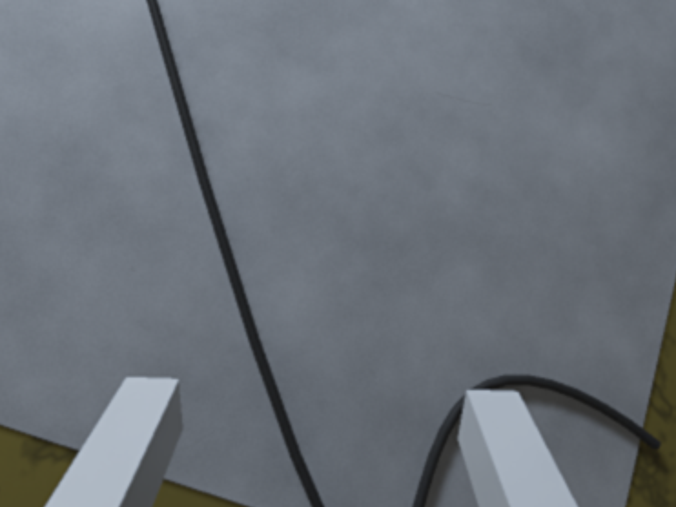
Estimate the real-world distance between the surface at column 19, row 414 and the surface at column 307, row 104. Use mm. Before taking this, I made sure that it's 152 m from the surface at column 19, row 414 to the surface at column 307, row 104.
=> 152 m can't be right. It looks like about 152 mm.
